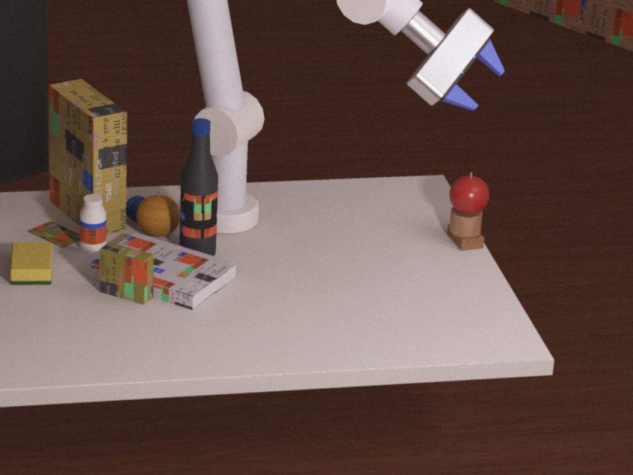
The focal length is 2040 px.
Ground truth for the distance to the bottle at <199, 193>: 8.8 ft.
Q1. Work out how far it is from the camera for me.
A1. 8.8 ft

